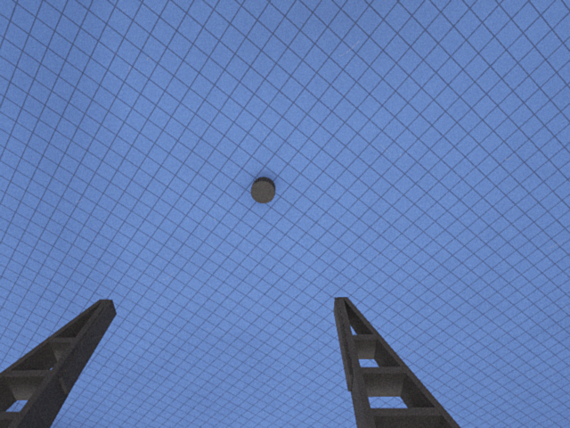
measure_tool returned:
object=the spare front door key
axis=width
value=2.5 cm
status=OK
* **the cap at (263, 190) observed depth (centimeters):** 31
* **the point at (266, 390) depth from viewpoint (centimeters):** 45.2
